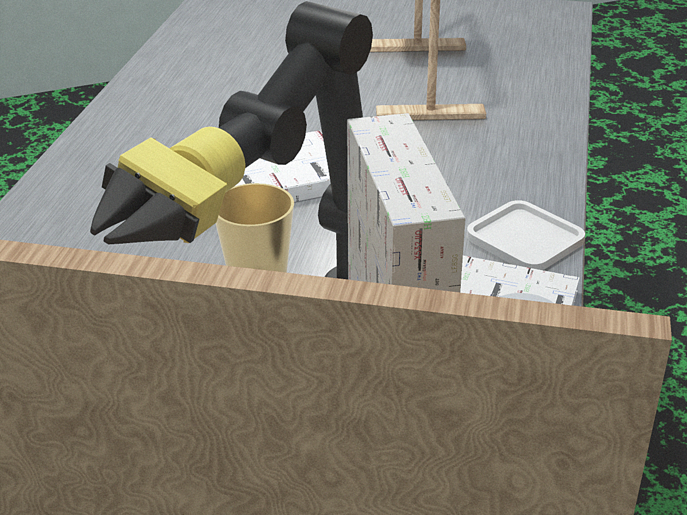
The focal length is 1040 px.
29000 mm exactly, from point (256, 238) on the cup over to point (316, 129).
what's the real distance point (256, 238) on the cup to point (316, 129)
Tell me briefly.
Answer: It looks closer to 435 mm, so I'd double-check that 29000 mm.
